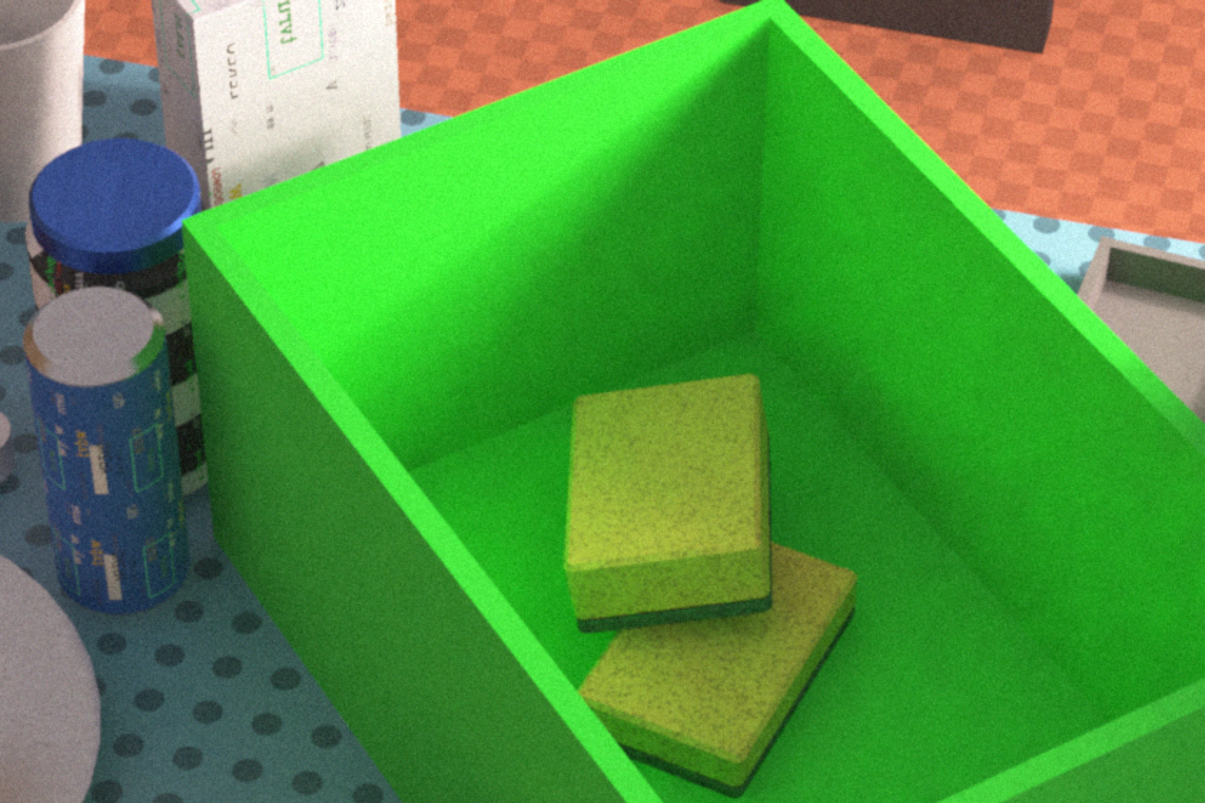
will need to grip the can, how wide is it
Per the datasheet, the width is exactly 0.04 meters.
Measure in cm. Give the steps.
True size ≈ 4.0 cm (your figure)
There's nothing to calculate: the width is 4.0 cm.
